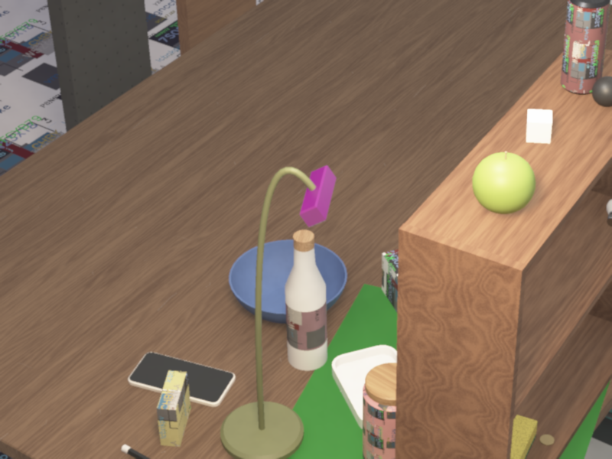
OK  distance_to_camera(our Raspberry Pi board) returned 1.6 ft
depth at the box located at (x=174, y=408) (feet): 6.6
